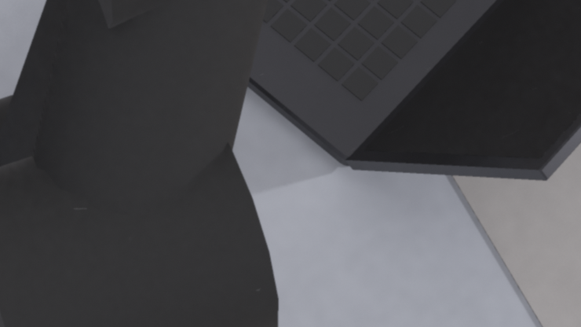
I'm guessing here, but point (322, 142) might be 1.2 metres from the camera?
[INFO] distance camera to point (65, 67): 1.2 metres
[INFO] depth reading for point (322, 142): 1.9 metres
